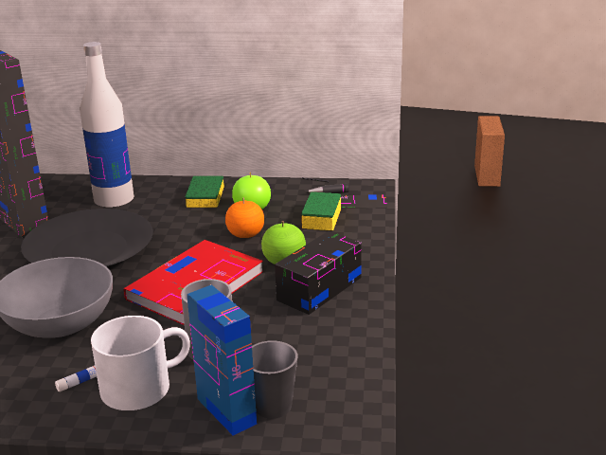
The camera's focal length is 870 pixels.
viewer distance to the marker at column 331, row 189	1648 mm
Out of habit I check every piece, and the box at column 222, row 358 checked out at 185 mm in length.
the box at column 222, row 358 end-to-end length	185 mm
